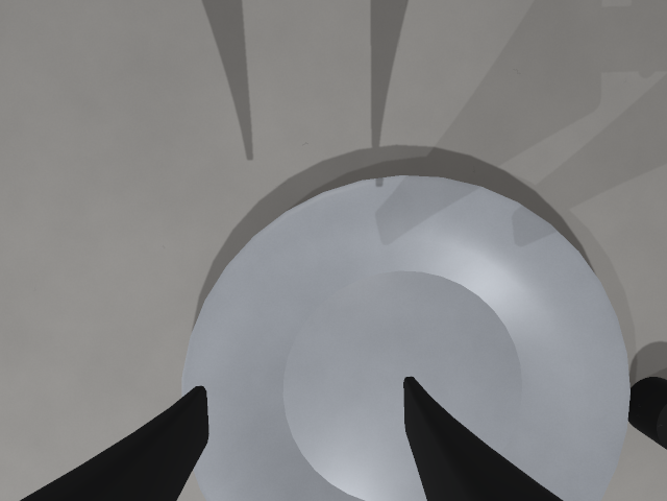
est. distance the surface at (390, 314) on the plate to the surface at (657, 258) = 146 millimeters.
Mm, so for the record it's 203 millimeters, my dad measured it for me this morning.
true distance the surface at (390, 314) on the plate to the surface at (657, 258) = 203 millimeters.
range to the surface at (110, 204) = 310 millimeters.
